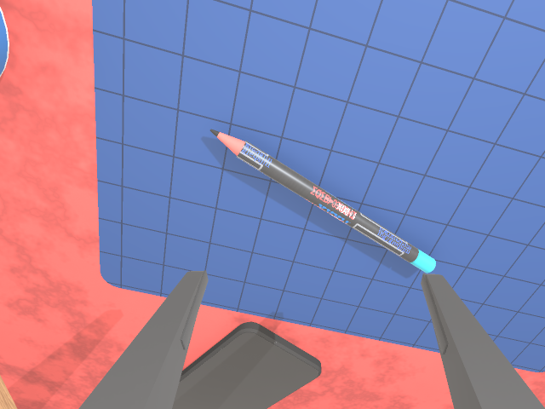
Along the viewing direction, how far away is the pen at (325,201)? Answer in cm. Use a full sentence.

Measured from the camera, the pen at (325,201) is 18.3 centimeters away.

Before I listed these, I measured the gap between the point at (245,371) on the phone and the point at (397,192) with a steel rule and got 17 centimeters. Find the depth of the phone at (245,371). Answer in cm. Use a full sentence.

The phone at (245,371) has a depth from the camera of 26.9 centimeters.

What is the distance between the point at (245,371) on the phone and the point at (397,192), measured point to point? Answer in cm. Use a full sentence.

The straight-line distance between the point at (245,371) on the phone and the point at (397,192) is 17 centimeters.

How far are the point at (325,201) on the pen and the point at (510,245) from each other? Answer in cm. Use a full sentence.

A string stretched from the point at (325,201) on the pen to the point at (510,245) would measure 11 centimeters.

